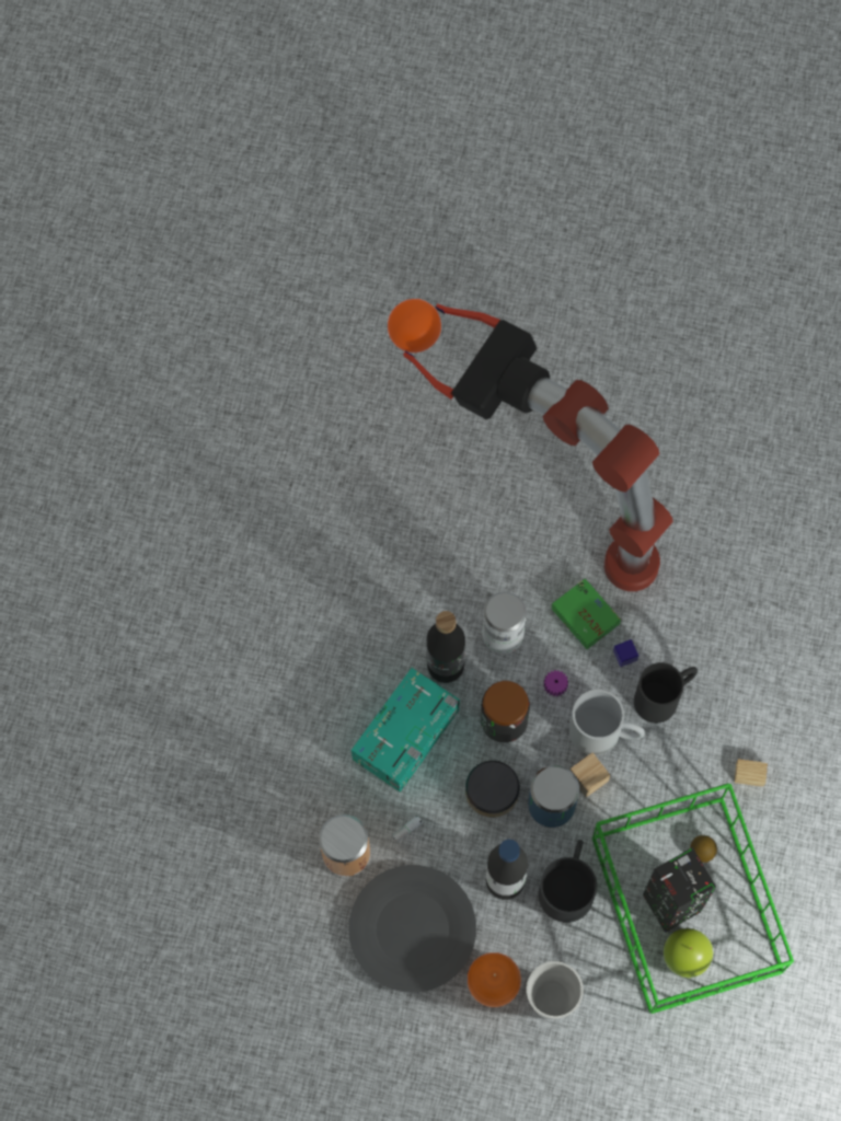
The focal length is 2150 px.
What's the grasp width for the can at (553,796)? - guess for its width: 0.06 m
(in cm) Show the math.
Distance from the camera: about 324.0 cm
Opposite edges: (530, 790), (576, 802)
Apparent span = sqrt((576 - 530)^2 + (802 - 790)^2) = 48 px
Physical span = distance from the camera * apparent span / focal length = 324.0 * 48 / 2150 = 7.2 cm
